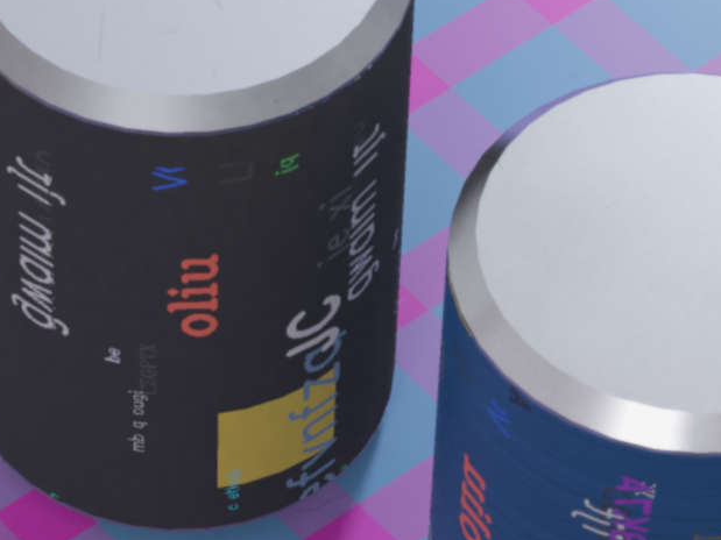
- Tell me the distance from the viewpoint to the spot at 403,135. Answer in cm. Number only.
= 82.5
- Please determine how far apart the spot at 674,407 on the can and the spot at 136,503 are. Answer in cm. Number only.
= 13.8
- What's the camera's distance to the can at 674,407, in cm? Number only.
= 74.5
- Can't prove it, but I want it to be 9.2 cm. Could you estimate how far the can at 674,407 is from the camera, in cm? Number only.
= 74.5
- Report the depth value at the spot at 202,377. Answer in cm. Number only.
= 82.8
